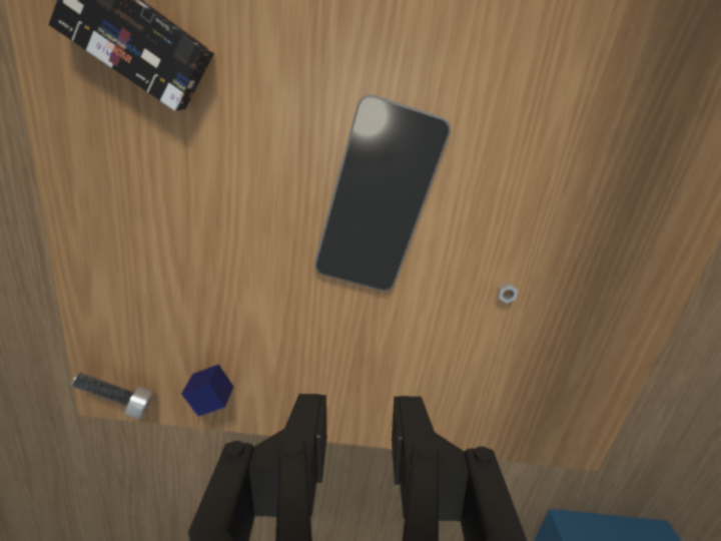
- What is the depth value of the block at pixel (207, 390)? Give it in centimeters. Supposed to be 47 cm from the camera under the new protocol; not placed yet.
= 41.4
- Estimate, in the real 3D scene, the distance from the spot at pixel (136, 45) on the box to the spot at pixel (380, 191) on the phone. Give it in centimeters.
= 20.5
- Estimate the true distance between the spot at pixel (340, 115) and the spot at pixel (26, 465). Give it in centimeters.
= 192.9
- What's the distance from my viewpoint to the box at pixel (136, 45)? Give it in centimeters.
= 29.9
